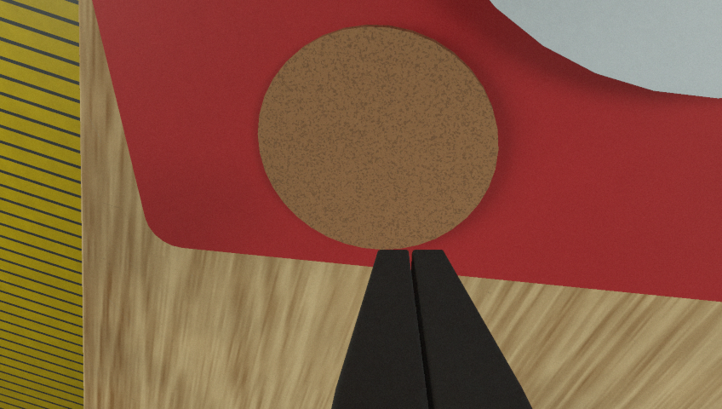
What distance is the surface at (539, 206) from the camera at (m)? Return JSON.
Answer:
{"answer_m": 0.228}
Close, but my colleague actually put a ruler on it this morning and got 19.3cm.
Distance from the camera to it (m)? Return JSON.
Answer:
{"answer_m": 0.193}
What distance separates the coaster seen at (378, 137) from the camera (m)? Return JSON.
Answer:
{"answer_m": 0.184}
